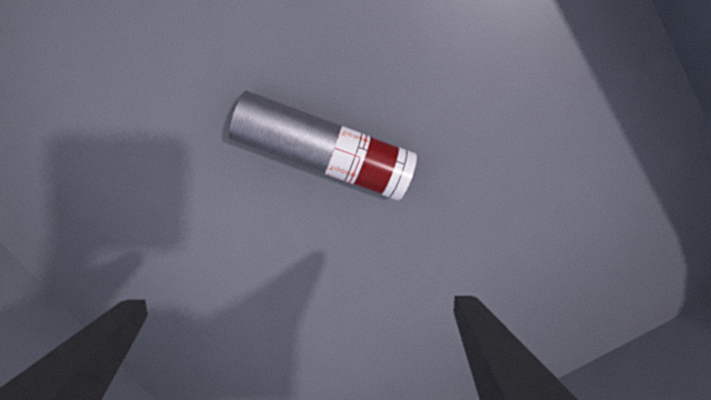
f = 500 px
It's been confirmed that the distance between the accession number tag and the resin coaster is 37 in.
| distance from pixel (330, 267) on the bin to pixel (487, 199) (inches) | 2.7 |
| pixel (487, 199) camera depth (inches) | 7.7 |
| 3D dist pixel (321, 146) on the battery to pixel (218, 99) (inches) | 1.8 |
